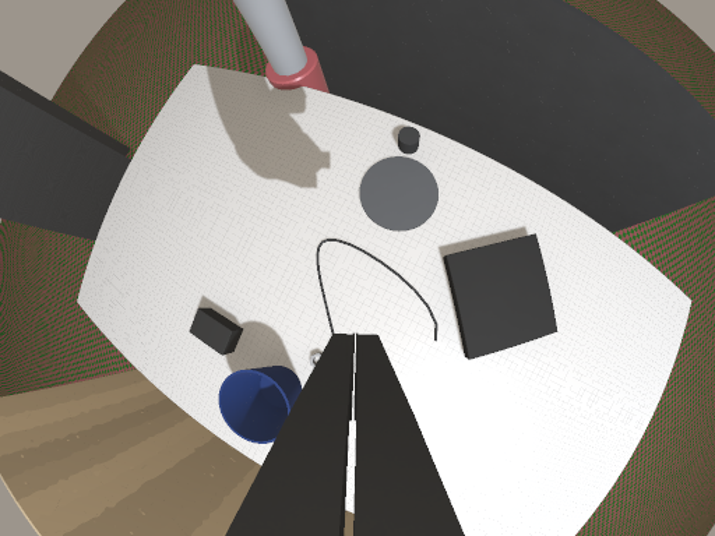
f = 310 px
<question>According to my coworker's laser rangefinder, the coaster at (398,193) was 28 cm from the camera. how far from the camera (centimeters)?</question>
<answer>28 cm</answer>
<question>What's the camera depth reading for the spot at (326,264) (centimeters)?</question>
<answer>About 28.4 cm</answer>
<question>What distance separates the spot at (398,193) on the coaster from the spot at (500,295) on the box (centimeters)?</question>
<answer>About 13.1 cm</answer>
